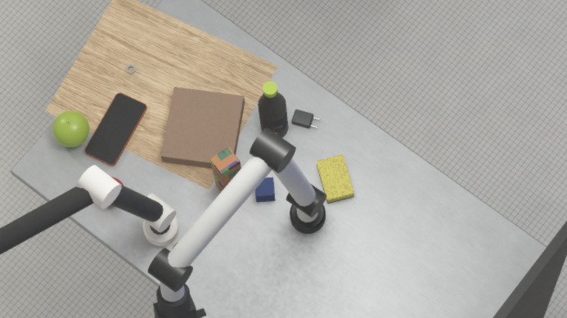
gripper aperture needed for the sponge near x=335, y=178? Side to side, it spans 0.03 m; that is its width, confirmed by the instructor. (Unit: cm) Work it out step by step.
Actual size ≈ 3.0 cm (given)
There's nothing to calculate: the width is 3.0 cm.
